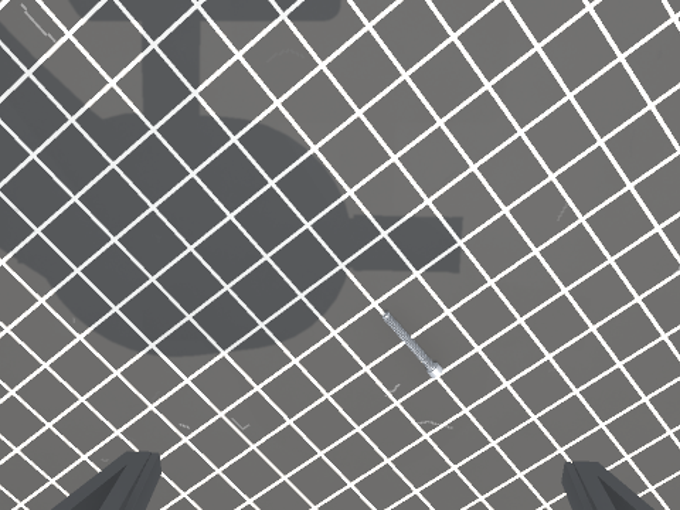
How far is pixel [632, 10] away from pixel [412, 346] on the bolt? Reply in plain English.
Measured in 3D, the distance from pixel [412, 346] on the bolt to pixel [632, 10] is 4.6 inches.
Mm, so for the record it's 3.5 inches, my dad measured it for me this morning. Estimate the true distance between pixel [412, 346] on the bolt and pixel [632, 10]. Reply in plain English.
Straight-line distance, pixel [412, 346] on the bolt to pixel [632, 10]: 3.5 inches.
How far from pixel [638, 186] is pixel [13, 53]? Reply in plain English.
A straight line from pixel [13, 53] to pixel [638, 186] would be 5.6 inches long.
